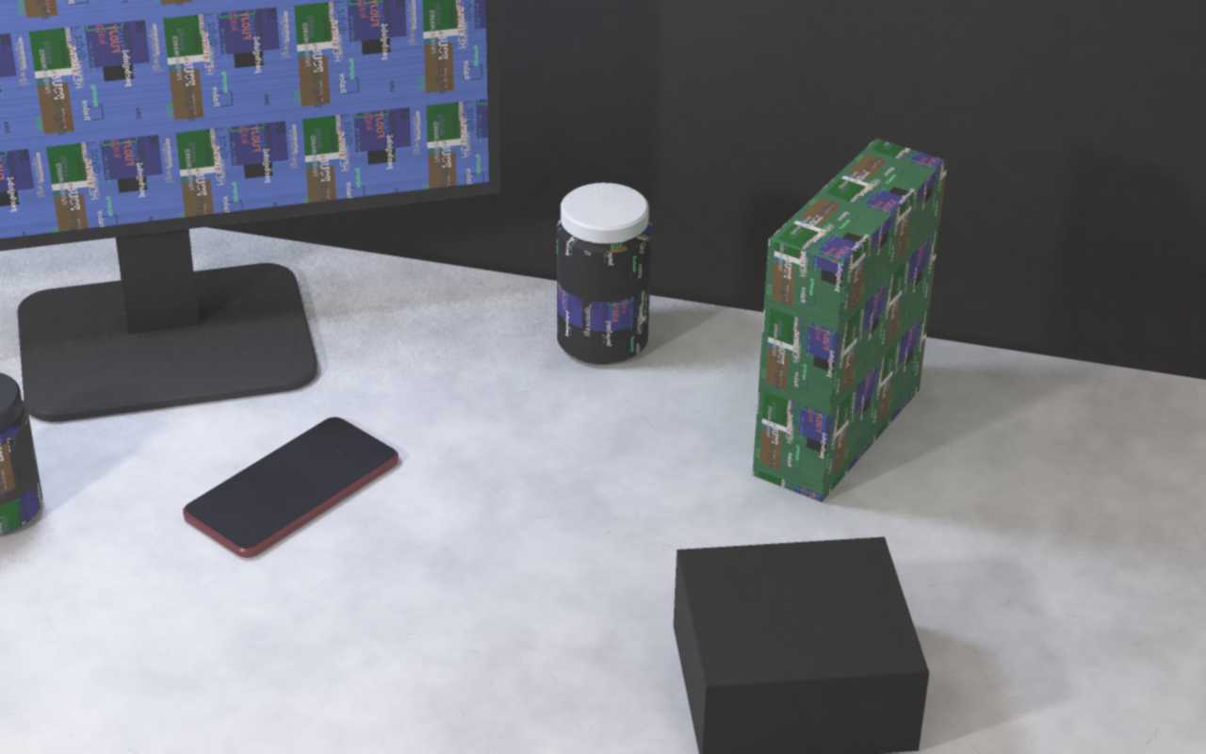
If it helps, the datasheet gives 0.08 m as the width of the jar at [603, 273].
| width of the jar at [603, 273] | 0.08 m. |
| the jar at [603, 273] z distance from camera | 1.92 m. |
